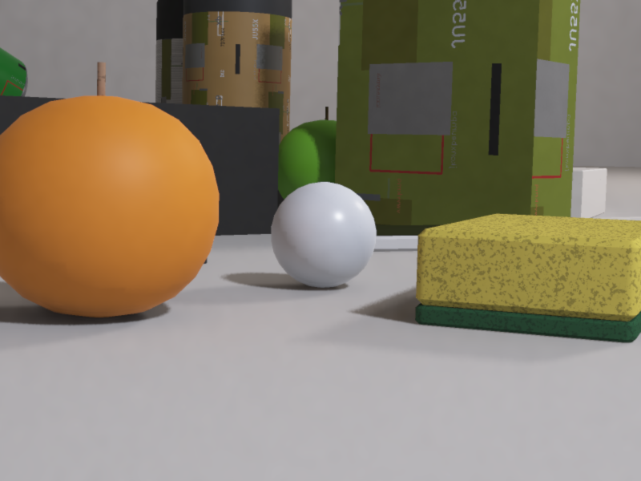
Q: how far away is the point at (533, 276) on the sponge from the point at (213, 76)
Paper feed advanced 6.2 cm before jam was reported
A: 56.5 cm.
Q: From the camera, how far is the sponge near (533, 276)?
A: 31.4 cm.
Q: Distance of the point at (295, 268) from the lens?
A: 39.6 cm.
